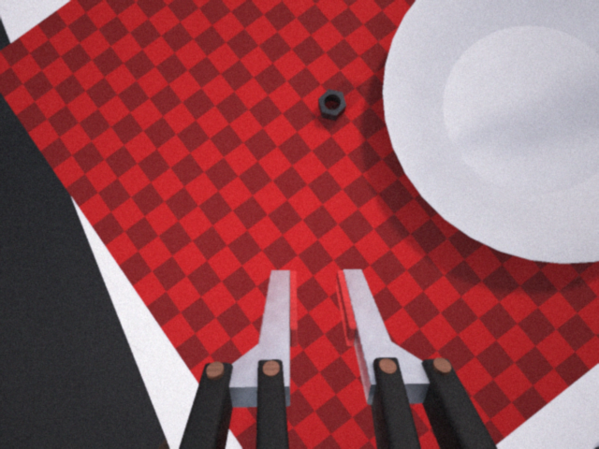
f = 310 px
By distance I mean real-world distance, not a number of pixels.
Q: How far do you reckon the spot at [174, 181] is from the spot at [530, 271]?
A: 9.2 in
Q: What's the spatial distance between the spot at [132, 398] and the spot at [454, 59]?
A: 44.6 in
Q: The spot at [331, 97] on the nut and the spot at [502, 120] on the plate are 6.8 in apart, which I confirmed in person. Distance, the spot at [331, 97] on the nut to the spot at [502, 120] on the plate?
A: 6.8 in
